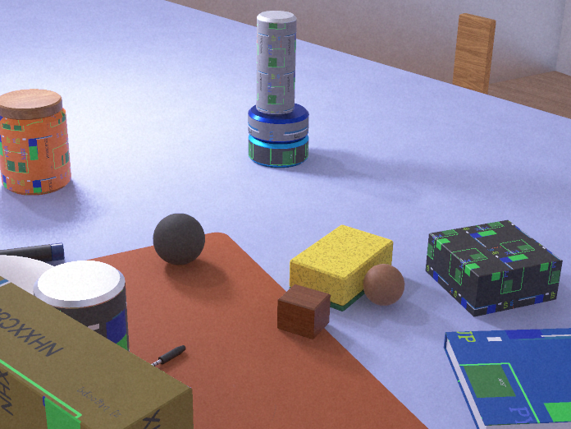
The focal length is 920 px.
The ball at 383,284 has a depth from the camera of 36in.
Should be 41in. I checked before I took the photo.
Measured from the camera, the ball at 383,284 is 41in away.
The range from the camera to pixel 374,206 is 52in.
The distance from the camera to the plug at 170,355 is 38in.
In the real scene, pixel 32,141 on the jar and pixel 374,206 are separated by 19in, point to point.
